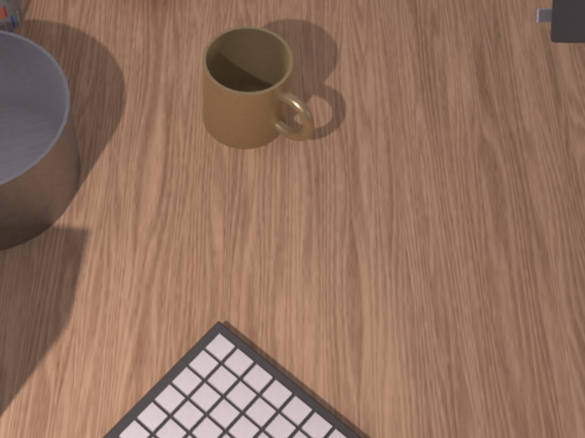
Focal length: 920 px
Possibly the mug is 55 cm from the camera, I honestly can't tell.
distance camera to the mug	84.8 cm.
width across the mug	7.7 cm.
